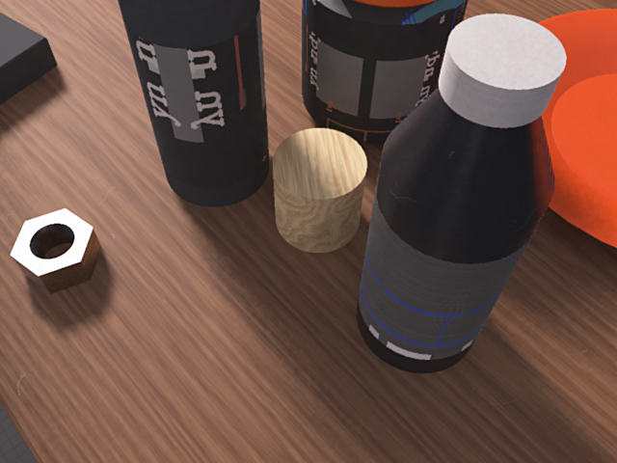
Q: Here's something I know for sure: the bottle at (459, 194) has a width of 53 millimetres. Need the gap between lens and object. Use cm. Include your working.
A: Actual size = 5.3 cm (as stated)
Endpoints: (382, 150), (533, 232)
Apparent size = sqrt((533 - 382)^2 + (232 - 150)^2) = 172 px
Focal length ≈ 610 px
Distance = focal length * actual size / apparent size = 610 * 5.3 / 172 = 18.8 cm
